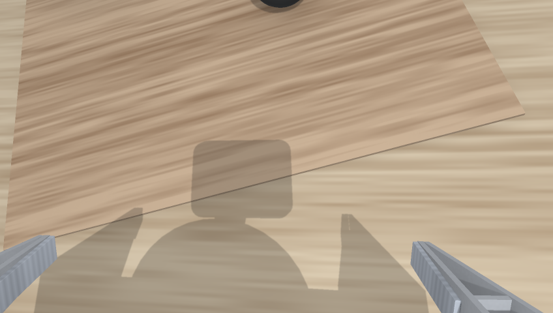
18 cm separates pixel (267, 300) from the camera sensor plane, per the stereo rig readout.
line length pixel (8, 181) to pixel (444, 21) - 25 cm.
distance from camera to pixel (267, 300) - 18 cm.
